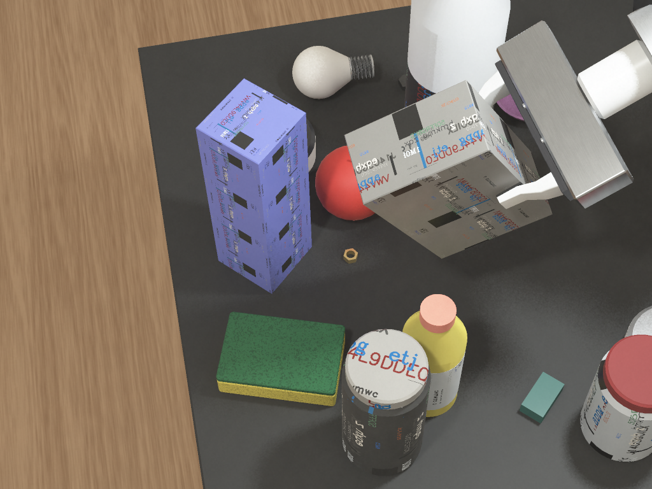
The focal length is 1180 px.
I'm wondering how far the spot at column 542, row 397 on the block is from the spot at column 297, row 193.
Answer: Around 11.5 inches, point to point.
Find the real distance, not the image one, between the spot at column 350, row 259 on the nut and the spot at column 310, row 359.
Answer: approx 5.1 inches
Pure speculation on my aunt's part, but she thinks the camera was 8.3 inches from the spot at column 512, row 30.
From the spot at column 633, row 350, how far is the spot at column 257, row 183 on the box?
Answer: Around 13.6 inches.
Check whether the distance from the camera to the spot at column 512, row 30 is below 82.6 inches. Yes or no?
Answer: yes
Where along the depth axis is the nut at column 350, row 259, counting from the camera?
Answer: Depth: 46.2 inches.
